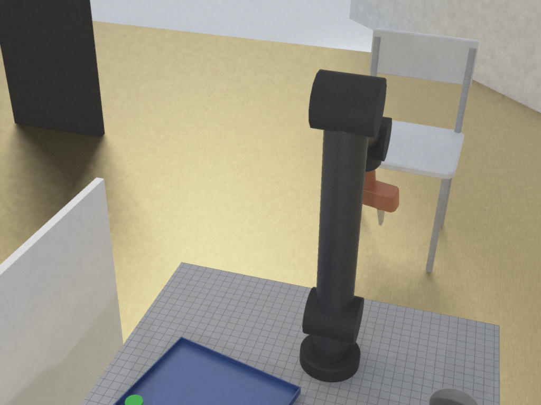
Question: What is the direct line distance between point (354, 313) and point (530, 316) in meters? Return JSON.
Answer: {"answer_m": 1.513}

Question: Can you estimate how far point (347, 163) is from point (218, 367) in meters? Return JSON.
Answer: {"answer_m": 0.532}

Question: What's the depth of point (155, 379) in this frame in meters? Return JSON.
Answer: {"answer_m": 1.295}

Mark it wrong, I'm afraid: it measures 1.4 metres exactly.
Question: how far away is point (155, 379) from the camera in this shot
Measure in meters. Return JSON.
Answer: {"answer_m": 1.4}

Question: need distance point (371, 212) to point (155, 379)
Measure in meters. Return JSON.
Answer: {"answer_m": 2.127}

